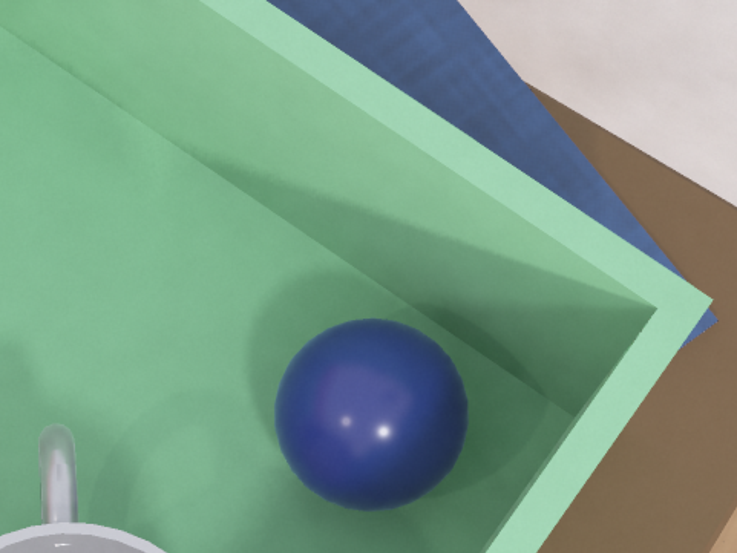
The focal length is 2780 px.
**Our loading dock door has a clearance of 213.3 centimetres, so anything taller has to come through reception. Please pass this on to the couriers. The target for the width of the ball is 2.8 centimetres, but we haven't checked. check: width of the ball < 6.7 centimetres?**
yes

